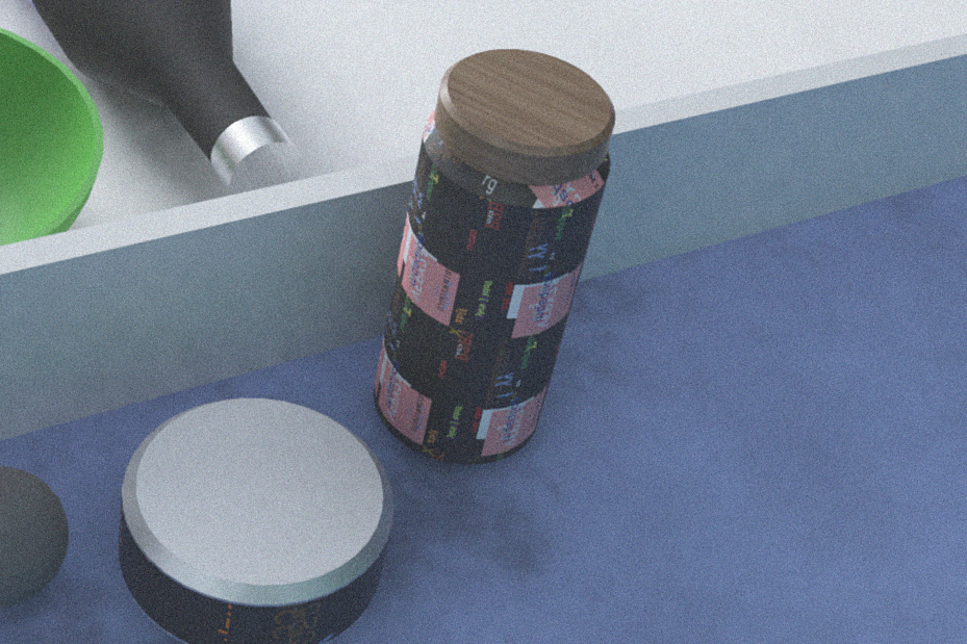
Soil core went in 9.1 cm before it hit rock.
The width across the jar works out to 5.9 cm.
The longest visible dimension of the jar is 14.6 cm.
